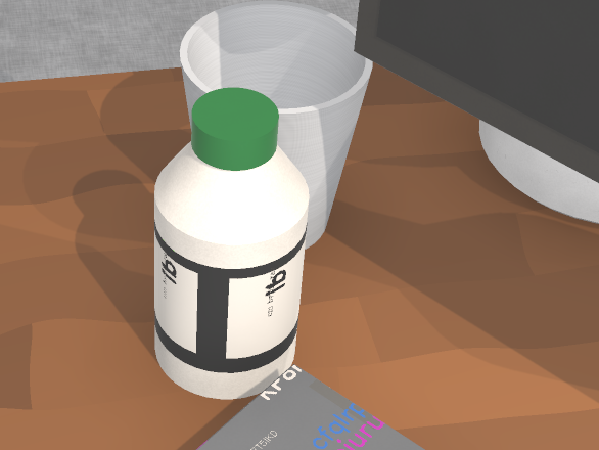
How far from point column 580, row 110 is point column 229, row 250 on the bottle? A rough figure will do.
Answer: That's roughly 13 centimetres.
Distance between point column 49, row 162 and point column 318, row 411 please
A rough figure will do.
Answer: Looks like 20 centimetres.
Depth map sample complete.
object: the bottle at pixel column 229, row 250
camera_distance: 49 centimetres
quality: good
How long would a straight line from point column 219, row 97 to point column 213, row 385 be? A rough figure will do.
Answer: 11 centimetres
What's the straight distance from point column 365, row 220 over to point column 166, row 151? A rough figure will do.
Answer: 10 centimetres
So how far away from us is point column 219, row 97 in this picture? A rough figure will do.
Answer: The depth is 49 centimetres.
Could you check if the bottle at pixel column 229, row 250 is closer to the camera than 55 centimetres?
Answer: yes
